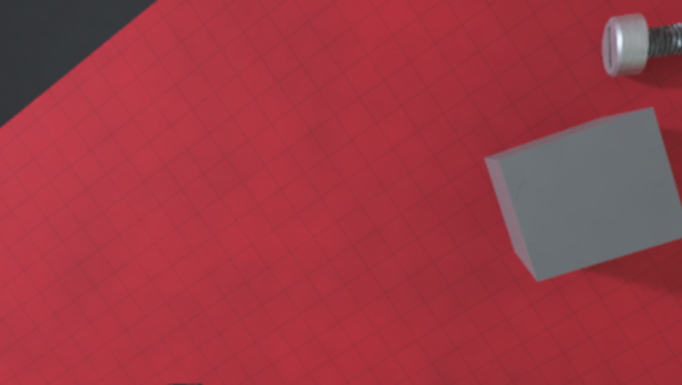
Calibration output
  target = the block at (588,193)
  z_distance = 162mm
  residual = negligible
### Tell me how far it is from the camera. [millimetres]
162

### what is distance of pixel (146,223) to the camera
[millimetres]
242

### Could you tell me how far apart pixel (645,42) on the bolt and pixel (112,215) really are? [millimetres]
214

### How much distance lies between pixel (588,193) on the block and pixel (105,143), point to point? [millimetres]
189

